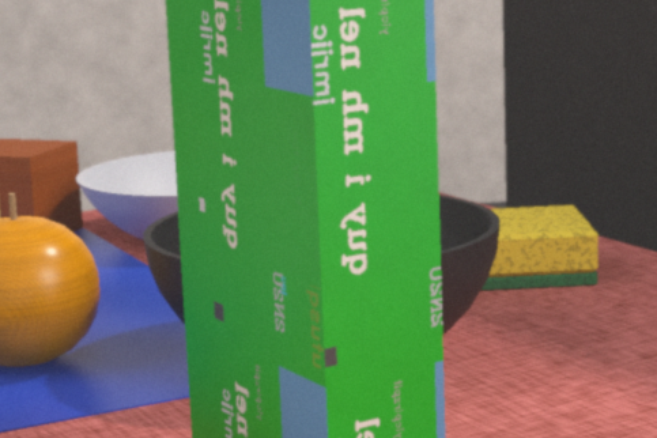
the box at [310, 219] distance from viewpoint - 0.463m
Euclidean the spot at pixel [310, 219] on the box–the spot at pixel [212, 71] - 0.062m
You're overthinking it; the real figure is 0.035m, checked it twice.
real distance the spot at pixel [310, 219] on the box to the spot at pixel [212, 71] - 0.035m
